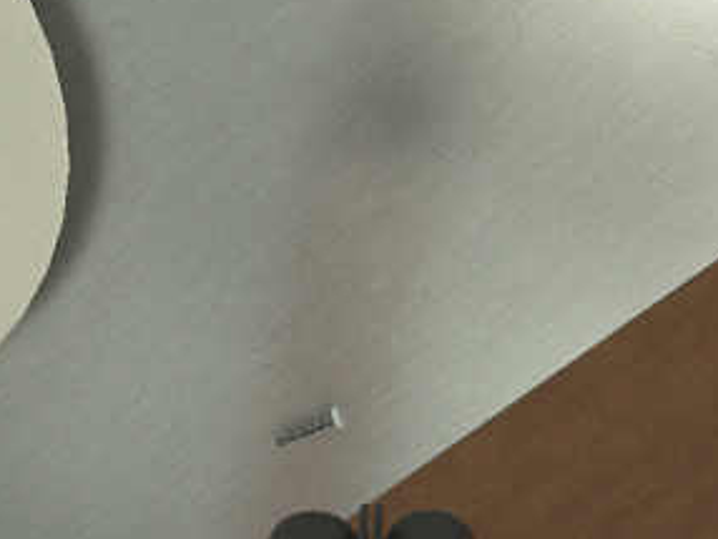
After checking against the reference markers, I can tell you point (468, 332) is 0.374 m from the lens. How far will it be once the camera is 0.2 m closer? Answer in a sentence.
Going by the figure you gave, it's 0.174 m.
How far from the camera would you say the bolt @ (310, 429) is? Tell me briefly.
0.384 m from the camera.
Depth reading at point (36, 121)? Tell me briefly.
Depth: 0.34 m.
